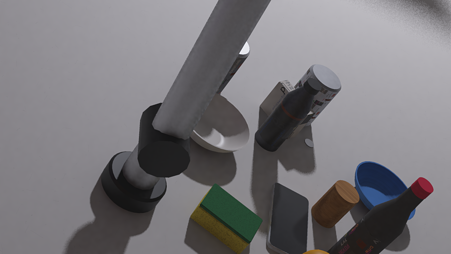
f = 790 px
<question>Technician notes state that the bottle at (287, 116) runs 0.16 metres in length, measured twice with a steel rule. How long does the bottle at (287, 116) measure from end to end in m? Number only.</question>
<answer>0.16</answer>
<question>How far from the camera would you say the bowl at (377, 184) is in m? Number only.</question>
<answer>1.52</answer>
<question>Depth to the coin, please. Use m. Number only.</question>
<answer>1.5</answer>
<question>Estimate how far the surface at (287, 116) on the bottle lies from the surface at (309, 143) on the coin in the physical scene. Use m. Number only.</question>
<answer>0.15</answer>
